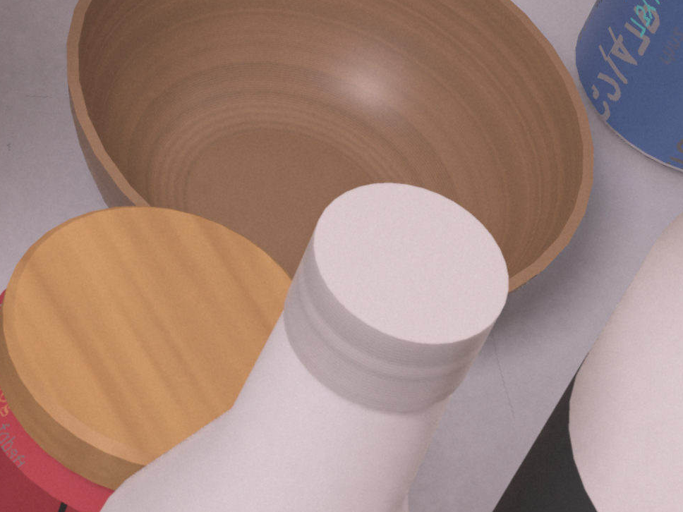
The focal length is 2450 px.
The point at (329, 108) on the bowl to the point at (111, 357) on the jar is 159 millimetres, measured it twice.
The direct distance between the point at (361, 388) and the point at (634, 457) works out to 67 millimetres.
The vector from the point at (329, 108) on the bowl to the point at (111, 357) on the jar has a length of 159 millimetres.
